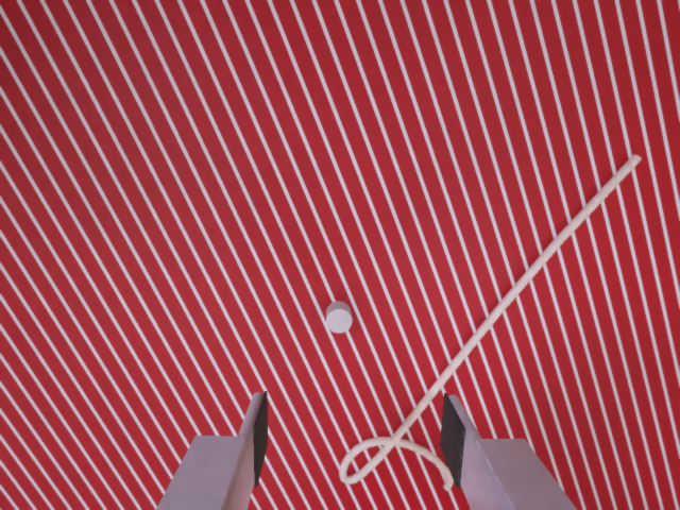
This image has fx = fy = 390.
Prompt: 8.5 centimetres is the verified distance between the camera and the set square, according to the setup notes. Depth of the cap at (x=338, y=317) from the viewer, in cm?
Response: 22.8

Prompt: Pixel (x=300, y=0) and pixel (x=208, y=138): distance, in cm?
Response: 8.6

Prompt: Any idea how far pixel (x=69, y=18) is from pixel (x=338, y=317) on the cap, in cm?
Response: 21.2

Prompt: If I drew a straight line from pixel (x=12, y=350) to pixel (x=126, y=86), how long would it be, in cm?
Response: 17.6

